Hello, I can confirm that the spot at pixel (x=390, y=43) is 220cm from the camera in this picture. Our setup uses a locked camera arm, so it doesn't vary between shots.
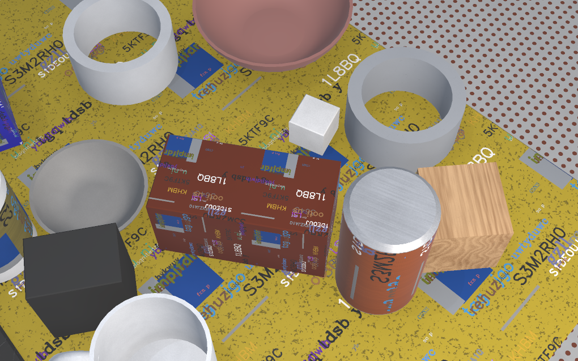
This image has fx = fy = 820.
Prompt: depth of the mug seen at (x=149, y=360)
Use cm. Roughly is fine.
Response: The camera is 69cm from the mug seen at (x=149, y=360).

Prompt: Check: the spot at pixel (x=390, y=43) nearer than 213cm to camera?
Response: Nope.

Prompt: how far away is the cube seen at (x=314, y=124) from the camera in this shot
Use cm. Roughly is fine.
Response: The camera is 77cm from the cube seen at (x=314, y=124).

